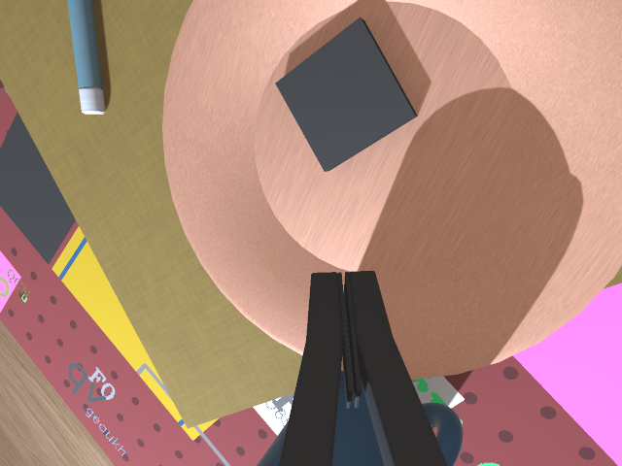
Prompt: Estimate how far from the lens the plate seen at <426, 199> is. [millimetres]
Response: Approx. 197mm

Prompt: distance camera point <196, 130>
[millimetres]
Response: Approx. 224mm

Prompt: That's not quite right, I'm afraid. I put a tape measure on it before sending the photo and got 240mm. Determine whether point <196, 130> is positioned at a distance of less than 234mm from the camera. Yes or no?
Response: No

